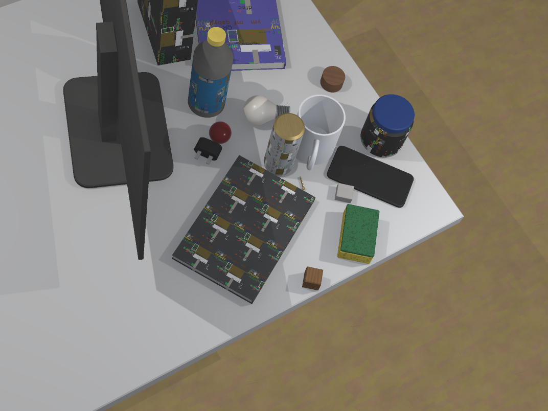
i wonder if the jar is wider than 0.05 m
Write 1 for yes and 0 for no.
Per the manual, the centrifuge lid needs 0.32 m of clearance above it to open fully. 1.
